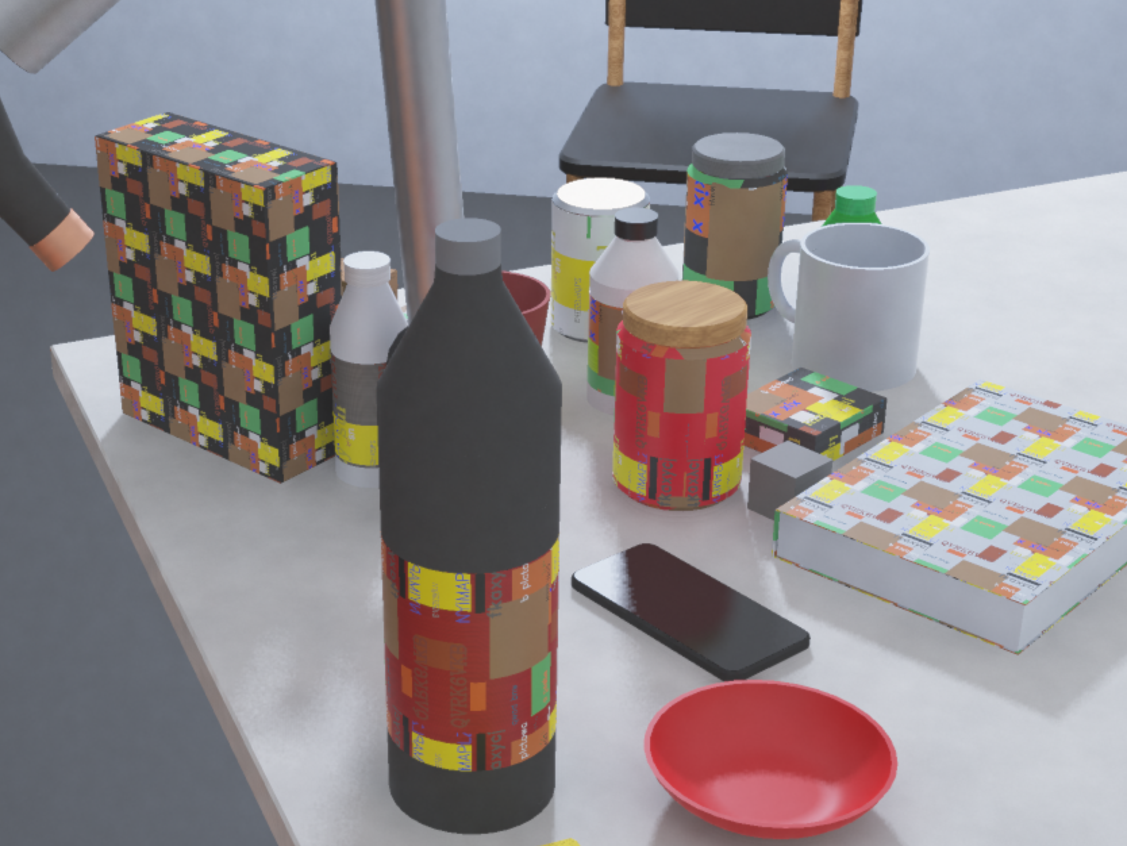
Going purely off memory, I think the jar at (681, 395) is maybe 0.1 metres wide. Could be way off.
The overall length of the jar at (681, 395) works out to 0.15 metres.
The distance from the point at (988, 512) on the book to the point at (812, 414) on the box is 0.17 metres.
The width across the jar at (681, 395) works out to 0.08 metres.
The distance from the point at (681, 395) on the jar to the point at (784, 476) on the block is 0.09 metres.
